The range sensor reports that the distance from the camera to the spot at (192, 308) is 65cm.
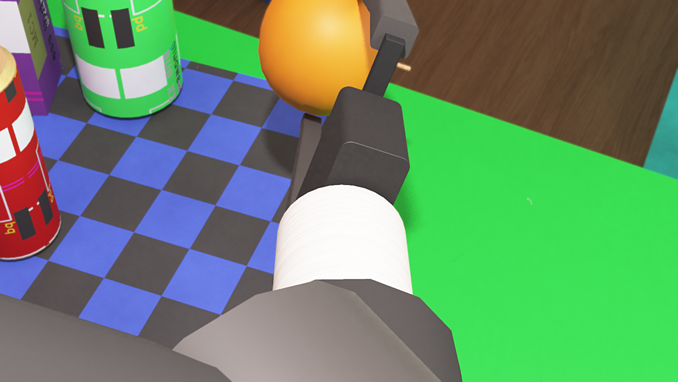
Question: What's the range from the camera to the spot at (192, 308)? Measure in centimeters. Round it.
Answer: 65cm

